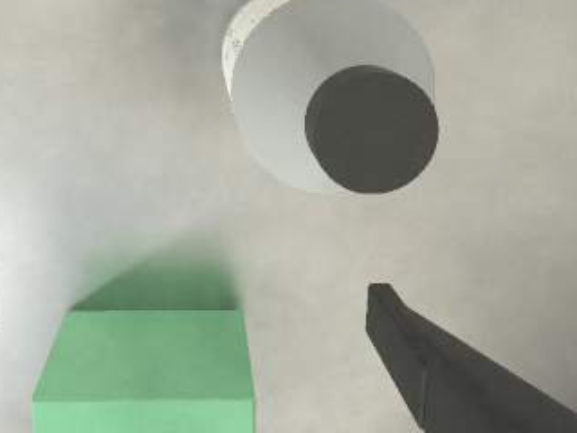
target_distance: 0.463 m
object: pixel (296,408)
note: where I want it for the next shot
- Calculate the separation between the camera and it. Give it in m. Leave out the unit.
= 0.383
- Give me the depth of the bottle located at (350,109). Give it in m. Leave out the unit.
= 0.162
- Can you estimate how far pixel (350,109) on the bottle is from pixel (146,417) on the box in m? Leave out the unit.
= 0.18
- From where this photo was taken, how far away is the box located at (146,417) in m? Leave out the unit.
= 0.286
